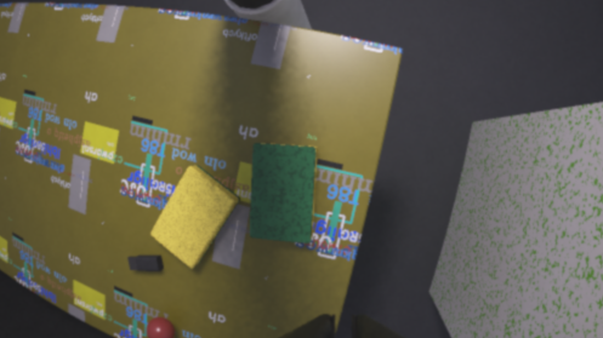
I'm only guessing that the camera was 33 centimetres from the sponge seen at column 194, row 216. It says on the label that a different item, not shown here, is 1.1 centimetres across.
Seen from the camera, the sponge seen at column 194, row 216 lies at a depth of 43.6 centimetres.
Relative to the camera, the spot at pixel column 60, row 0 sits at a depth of 114.9 centimetres.
